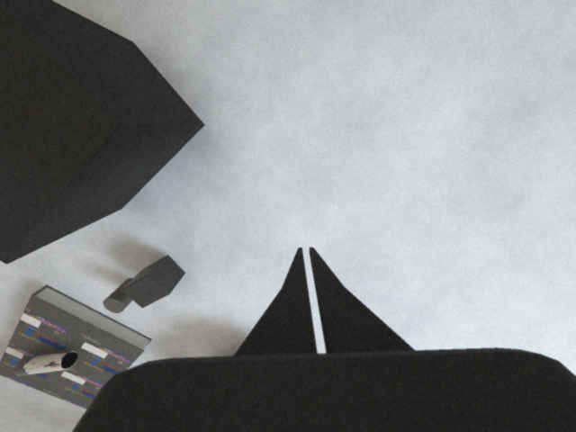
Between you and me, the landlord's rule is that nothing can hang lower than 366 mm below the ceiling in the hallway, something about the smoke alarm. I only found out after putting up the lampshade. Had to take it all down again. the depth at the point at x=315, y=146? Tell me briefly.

161 mm.

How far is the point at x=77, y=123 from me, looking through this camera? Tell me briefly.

About 82 mm.

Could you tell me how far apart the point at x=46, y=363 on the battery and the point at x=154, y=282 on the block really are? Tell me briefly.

Close to 203 mm.

